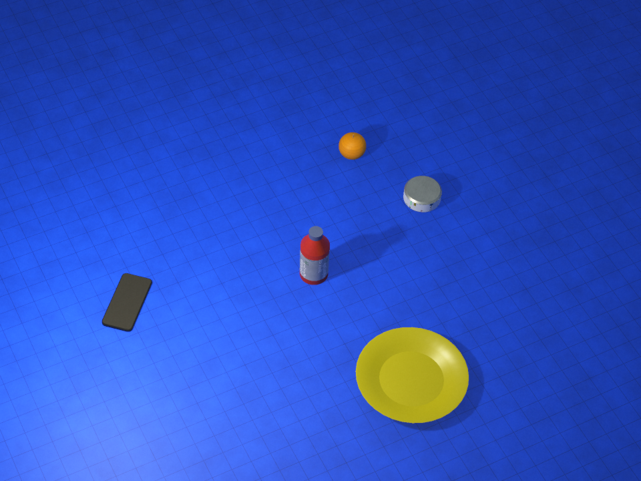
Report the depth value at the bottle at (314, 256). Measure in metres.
3.13 m.
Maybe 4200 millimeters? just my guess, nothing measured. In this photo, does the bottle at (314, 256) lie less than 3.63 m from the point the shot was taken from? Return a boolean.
True
